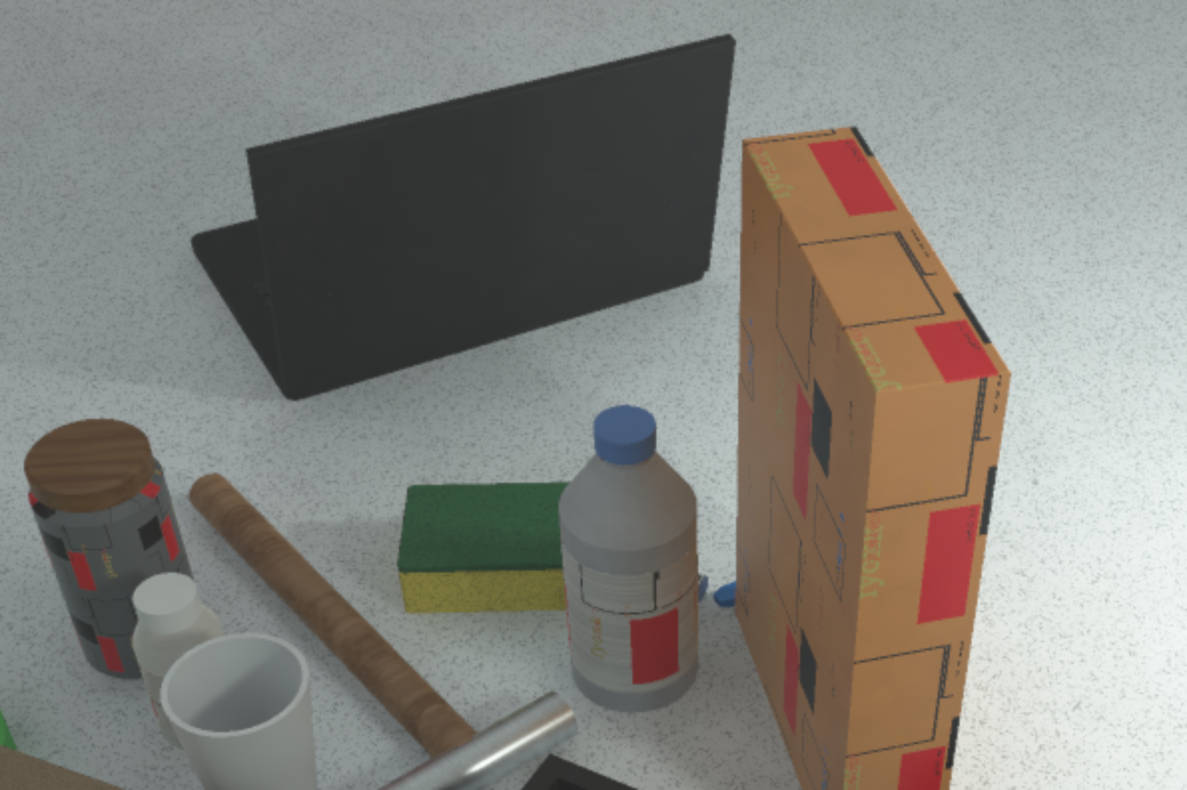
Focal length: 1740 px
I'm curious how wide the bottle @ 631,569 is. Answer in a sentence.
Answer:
The width across the bottle @ 631,569 works out to 6.6 cm.
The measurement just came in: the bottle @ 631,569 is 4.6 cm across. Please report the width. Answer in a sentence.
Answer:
Width-wise, the bottle @ 631,569 comes in at 4.6 cm.
